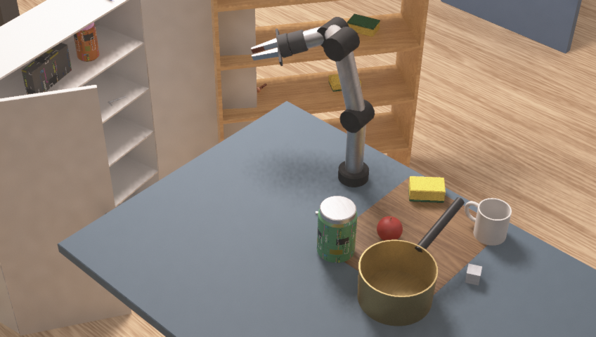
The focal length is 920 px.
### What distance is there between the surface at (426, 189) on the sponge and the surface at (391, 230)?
0.6 feet

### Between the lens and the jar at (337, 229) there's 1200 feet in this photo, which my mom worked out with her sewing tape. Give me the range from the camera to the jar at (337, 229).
That 1200 feet doesn't fit this picture. I'd estimate 6.7 feet.

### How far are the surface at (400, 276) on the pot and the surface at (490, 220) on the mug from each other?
0.8 feet

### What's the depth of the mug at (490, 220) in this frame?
6.9 feet

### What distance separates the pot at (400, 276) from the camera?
6.8 feet

